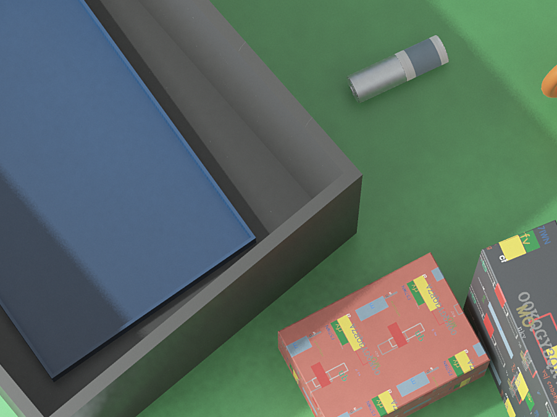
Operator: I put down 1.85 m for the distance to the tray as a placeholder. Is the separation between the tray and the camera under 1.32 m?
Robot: No.
